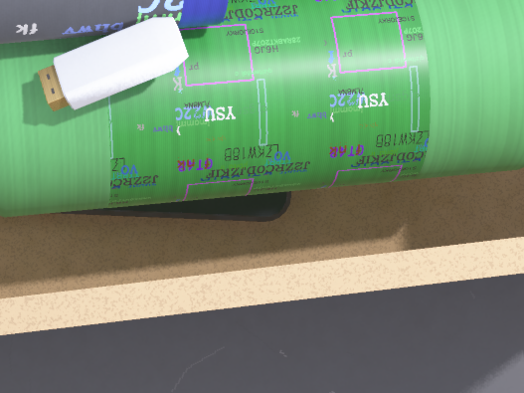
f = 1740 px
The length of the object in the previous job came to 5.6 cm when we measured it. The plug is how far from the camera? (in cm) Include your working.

Actual size: about 4.7 cm
Opposite edges: (44, 91), (180, 36)
Size in the image = sqrt((180 - 44)^2 + (91 - 36)^2) = 147 px
Distance = focal length * actual size / size in the image = 1740 * 4.7 / 147 = 55.6 cm
